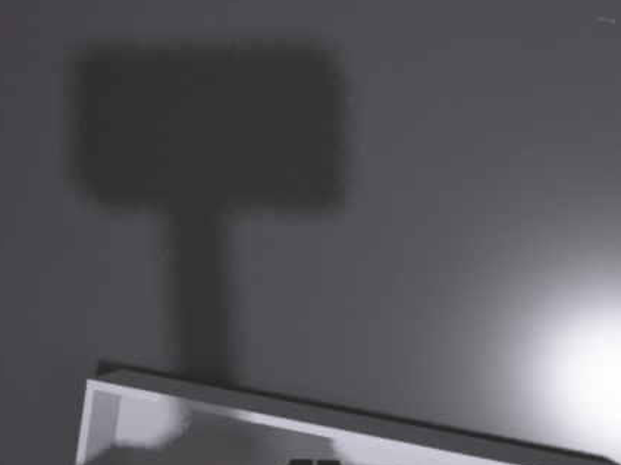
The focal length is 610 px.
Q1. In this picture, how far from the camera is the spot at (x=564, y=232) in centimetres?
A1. 15.2

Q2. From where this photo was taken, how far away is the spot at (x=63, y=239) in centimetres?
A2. 18.3

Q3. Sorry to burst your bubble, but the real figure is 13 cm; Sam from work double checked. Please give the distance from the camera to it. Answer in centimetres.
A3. 13

